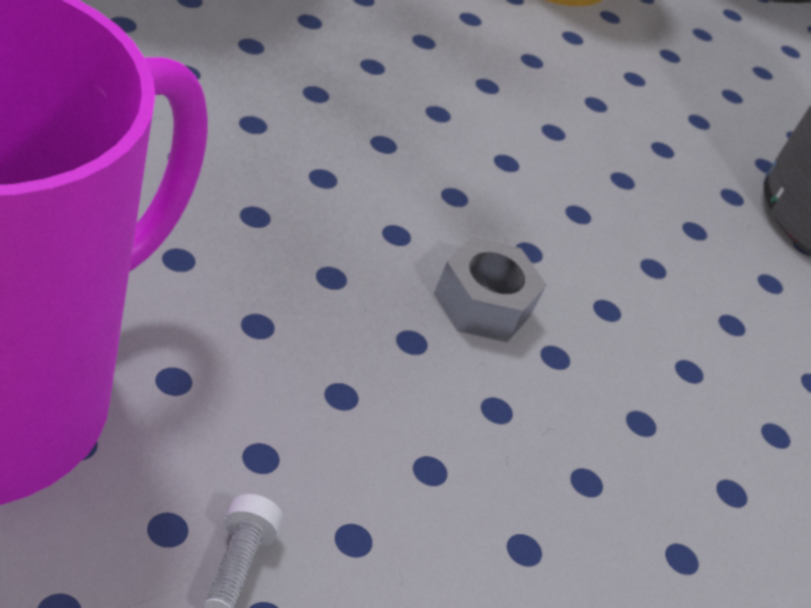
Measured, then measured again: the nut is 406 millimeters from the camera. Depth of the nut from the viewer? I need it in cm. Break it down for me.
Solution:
Depth = 40.6 cm (given)
Answer: 40.6 cm
